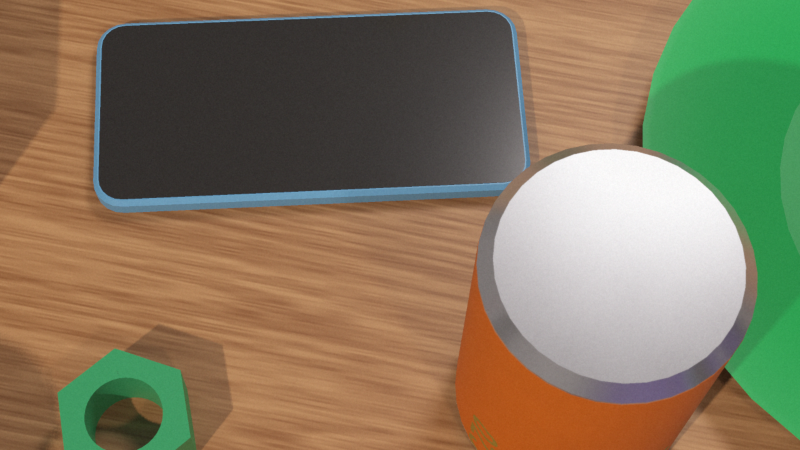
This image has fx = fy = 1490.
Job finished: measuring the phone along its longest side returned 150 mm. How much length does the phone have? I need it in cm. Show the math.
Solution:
True span = 15.0 cm (given)
No estimate is needed, so the answer is 15.0 cm.
